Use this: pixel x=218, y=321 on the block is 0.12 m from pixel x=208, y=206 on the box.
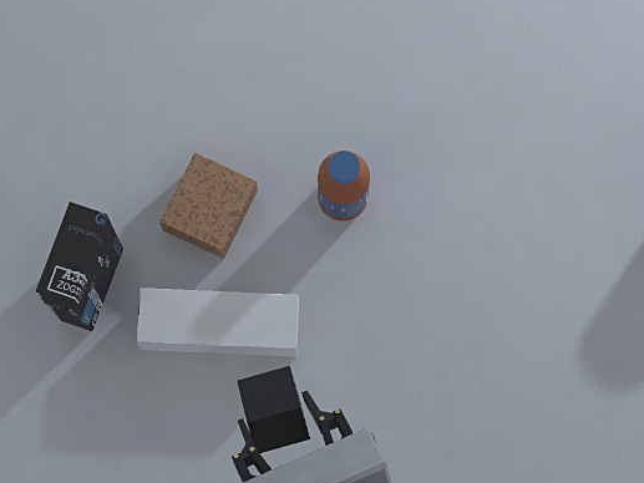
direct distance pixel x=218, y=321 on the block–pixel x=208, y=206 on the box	0.12 m
